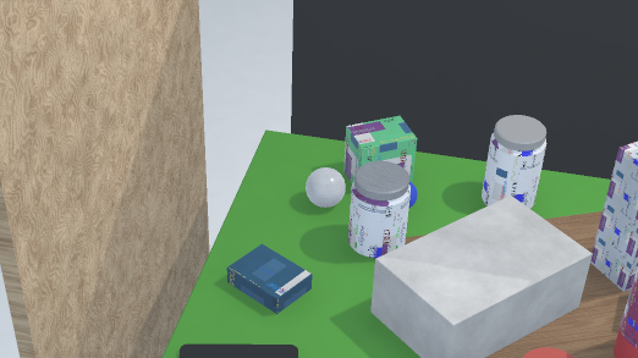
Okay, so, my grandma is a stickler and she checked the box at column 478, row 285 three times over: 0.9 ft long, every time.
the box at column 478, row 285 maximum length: 0.9 ft
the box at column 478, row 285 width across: 0.6 ft
